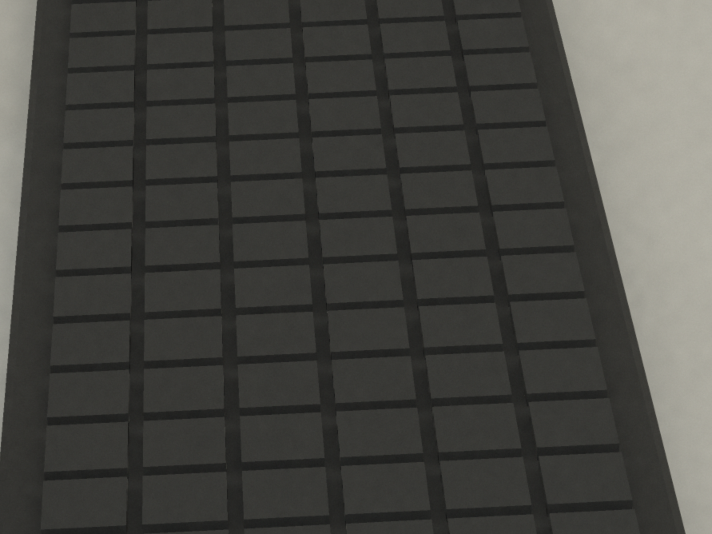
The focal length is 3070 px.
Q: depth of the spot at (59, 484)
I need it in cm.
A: 58.5 cm
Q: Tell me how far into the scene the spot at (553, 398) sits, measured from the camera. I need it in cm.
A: 60.9 cm
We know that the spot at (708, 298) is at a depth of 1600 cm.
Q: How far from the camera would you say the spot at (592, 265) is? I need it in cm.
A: 65.6 cm
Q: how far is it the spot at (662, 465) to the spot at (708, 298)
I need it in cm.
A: 8.7 cm
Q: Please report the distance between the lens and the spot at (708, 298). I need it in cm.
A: I think there's been a mix-up: it looks like 67 cm, not 1600 cm.
